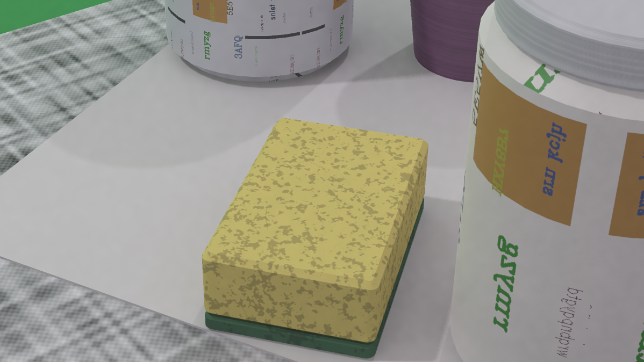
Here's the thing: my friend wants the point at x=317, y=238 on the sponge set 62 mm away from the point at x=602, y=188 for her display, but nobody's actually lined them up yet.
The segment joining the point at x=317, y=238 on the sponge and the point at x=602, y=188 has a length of 110 mm.
